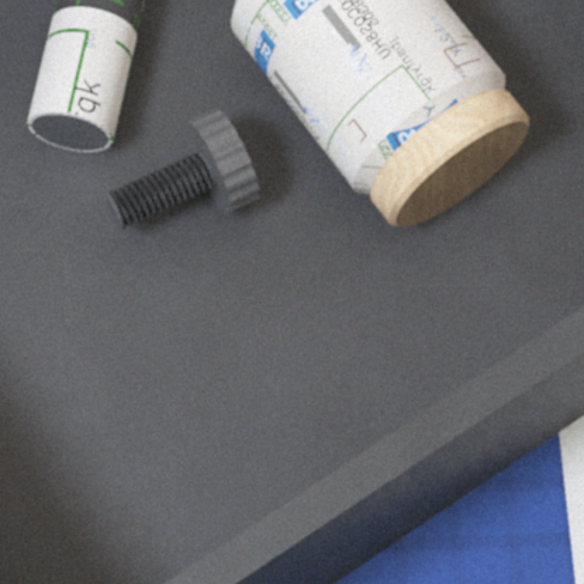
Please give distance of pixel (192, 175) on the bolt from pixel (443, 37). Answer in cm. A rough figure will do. 10 centimetres
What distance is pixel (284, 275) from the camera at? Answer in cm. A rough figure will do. 76 centimetres
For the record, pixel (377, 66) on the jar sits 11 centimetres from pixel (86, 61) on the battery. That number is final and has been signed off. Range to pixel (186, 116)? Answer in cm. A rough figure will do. 78 centimetres
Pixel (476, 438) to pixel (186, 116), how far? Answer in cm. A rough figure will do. 20 centimetres
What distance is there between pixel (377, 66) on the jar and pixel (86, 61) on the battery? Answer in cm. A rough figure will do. 11 centimetres
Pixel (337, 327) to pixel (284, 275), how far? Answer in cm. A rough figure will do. 3 centimetres
